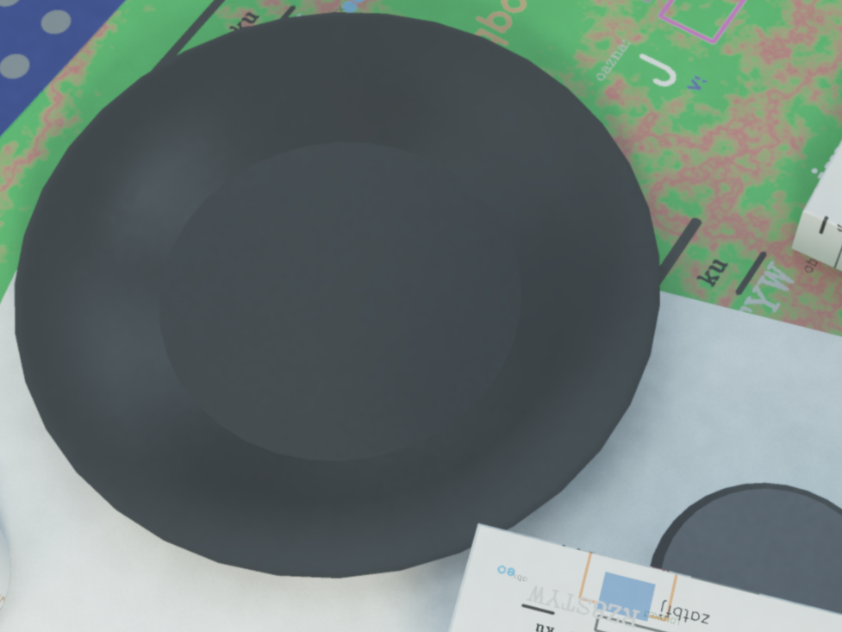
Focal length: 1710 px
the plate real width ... 9.7 in
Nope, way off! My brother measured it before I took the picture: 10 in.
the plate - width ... 10 in
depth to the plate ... 27.4 in
